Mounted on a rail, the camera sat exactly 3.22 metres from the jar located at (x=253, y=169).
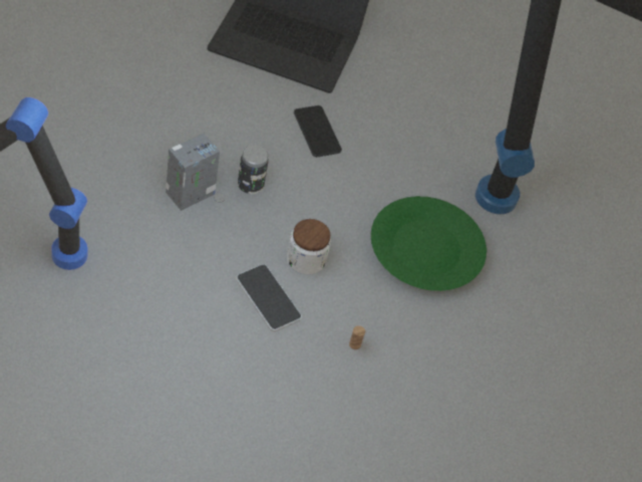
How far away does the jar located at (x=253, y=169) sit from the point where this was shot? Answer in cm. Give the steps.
Distance = 322.0 cm (given)
There's nothing to calculate: the depth is 322.0 cm.
